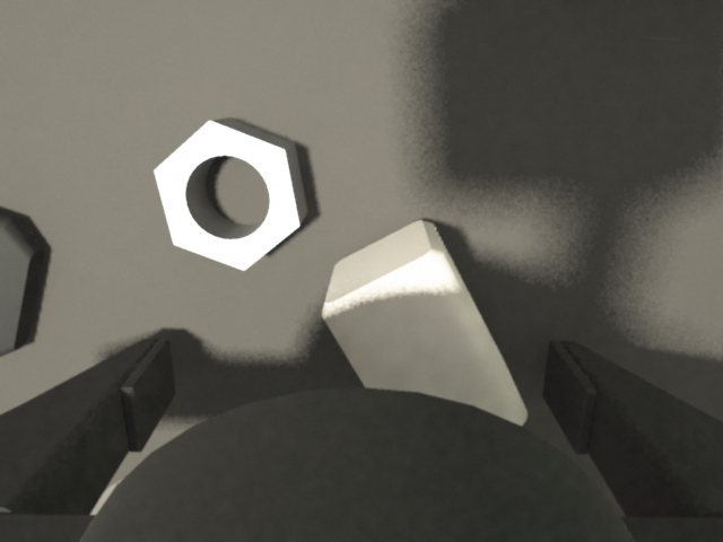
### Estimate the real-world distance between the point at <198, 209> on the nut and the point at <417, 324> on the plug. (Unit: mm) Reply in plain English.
Approximately 52 millimeters.

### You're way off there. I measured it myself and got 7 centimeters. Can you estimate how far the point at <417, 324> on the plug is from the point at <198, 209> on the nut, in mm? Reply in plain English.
It comes to 70 millimeters.

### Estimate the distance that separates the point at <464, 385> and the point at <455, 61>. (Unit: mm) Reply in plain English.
Straight line: 87 millimeters.

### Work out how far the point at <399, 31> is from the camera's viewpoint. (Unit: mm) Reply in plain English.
151 millimeters from the camera.

